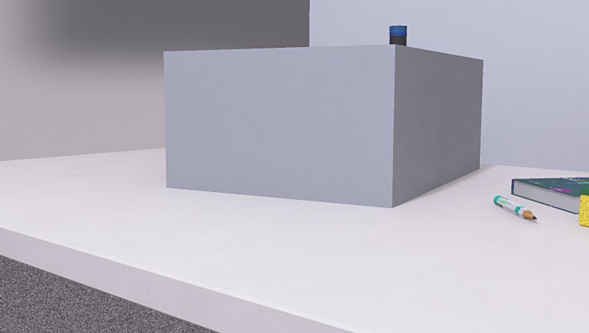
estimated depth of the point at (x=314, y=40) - 173.5 cm
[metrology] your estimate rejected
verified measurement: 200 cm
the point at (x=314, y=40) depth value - 200 cm
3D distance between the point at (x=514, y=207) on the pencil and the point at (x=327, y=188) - 22.6 cm
